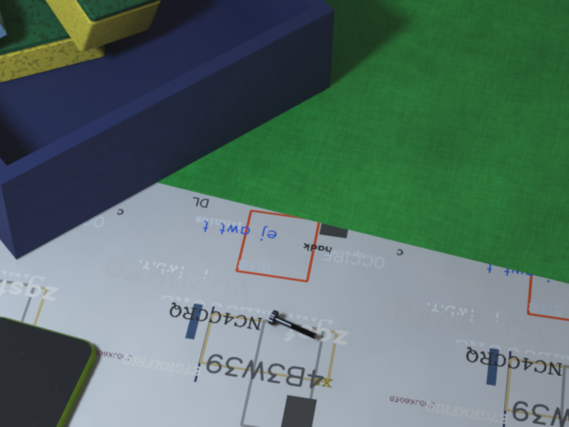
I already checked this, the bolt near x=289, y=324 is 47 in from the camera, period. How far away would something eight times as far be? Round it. 376 in.
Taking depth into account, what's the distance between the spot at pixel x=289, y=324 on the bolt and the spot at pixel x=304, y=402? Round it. Approx. 3 in.
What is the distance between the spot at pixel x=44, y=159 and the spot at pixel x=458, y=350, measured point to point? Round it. Approx. 15 in.
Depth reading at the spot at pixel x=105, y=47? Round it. Approx. 55 in.
